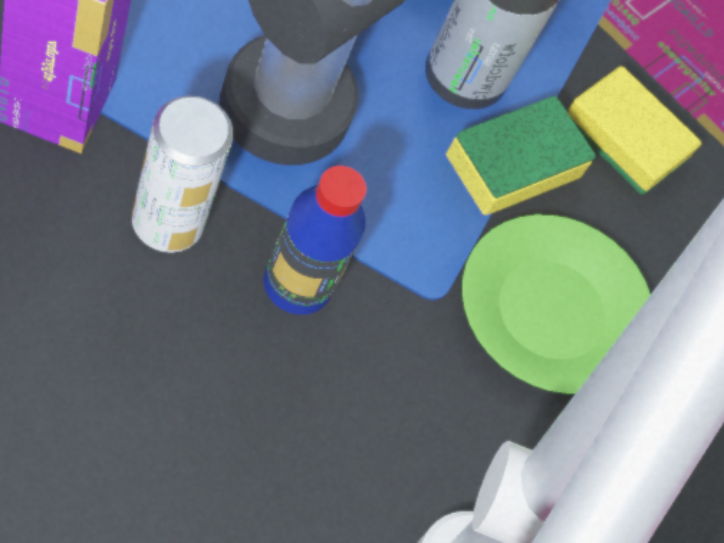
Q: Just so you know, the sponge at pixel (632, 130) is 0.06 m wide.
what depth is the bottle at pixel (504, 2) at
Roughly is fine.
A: 1.11 m
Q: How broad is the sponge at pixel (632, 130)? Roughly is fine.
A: 0.06 m
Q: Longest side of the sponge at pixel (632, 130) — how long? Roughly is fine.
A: 0.09 m
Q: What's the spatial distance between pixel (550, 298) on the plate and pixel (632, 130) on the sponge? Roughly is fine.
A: 0.15 m
